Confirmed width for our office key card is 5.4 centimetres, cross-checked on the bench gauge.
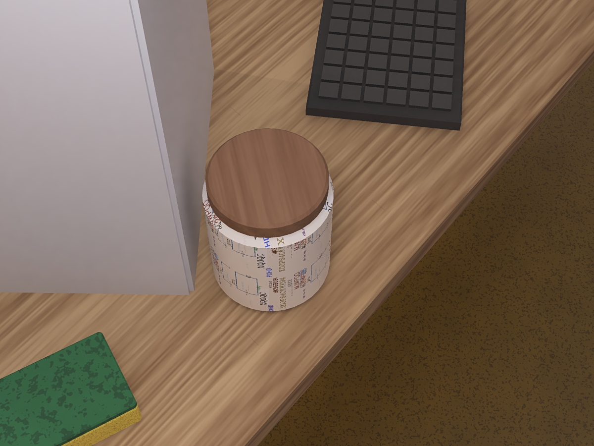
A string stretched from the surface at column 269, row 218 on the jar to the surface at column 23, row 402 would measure 20.4 centimetres.
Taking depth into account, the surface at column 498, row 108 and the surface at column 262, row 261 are 28.8 centimetres apart.
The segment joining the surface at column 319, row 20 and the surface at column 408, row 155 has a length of 17.1 centimetres.
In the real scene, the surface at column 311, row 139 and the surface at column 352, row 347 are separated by 63.2 centimetres, point to point.
